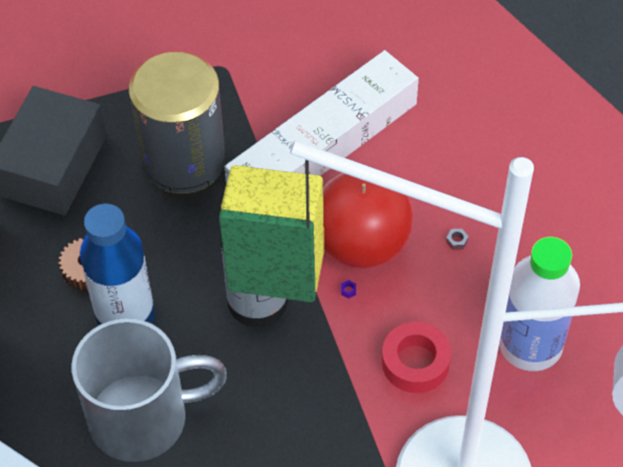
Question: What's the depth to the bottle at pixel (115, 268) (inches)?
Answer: 46.4

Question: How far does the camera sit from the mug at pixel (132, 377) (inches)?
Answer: 48.7

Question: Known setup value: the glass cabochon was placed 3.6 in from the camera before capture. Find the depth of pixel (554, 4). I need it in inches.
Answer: 104.7

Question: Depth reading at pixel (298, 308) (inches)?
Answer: 50.3

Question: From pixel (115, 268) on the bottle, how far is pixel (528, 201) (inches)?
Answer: 14.9

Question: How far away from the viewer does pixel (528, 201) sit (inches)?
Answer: 52.5

